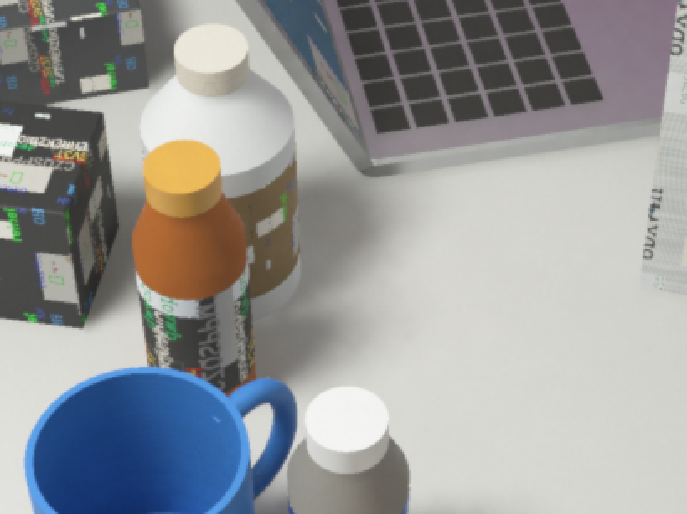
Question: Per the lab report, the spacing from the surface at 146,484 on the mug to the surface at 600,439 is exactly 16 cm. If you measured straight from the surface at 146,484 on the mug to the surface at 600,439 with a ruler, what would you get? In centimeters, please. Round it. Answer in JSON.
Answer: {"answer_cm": 16}

